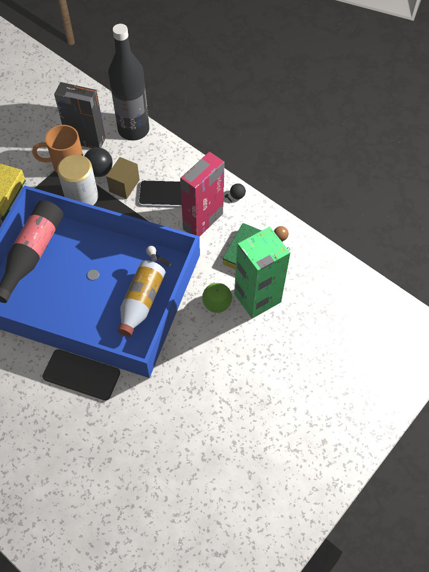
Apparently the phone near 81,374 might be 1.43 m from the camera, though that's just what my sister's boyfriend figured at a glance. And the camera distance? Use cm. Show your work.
Physical size ≈ 6.8 cm
Edges: (76, 390), (86, 358)
Apparent size = √((86 - 76)² + (390 - 358)²) = 34 px
Focal length ≈ 730 px
Distance = focal length × physical size / apparent size = 730 × 6.8 / 34 = 146.0 cm
